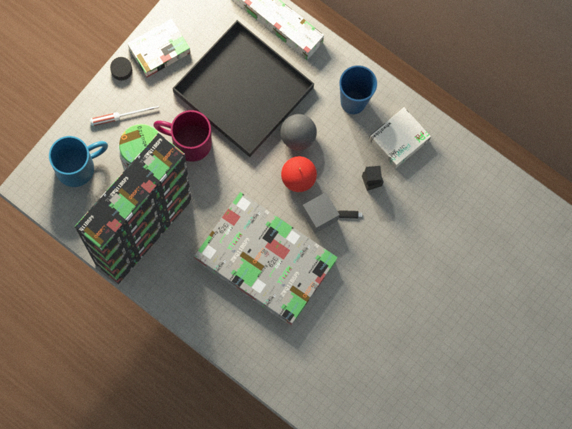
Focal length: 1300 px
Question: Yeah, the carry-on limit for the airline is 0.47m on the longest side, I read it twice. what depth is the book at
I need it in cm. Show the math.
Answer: Real size: about 21.3 cm
Endpoints: (216, 224), (314, 292)
Size in pixels = sqrt((314 - 216)^2 + (292 - 224)^2) = 119 px
Depth = focal length * real size / size in pixels = 1300 * 21.3 / 119 = 232.7 cm
